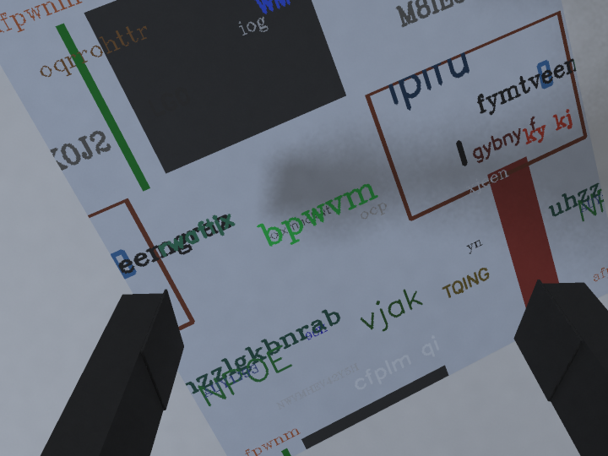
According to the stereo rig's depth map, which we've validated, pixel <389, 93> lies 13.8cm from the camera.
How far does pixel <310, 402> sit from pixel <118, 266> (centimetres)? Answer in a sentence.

Measured point to point, pixel <118, 266> and pixel <310, 402> are 8.6 centimetres apart.

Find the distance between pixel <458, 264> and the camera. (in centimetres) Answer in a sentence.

The depth of pixel <458, 264> is 15.6 centimetres.

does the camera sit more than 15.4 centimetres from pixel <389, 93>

No.

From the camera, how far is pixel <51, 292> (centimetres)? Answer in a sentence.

Relative to the camera, pixel <51, 292> sits at a depth of 13 centimetres.

